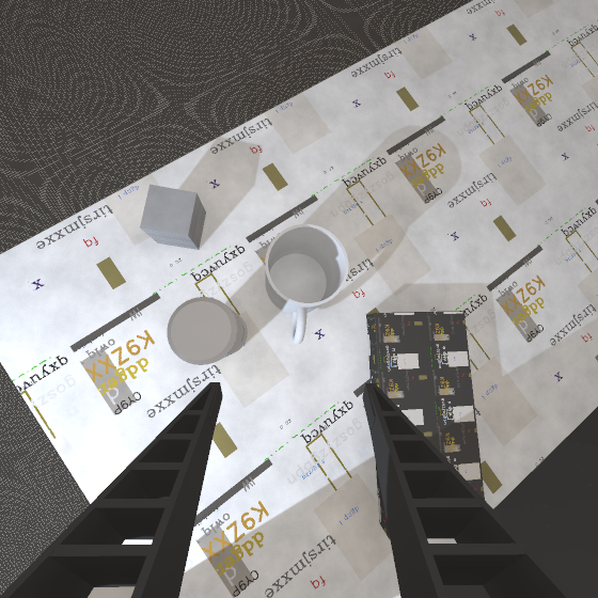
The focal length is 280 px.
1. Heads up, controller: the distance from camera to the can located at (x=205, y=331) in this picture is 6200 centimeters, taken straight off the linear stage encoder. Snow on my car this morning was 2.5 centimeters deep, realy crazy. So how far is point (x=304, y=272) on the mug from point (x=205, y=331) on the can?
17.9 centimeters
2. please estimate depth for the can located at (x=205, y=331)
It looks closer to 21.7 centimeters, so I'd double-check that 6200 centimeters.
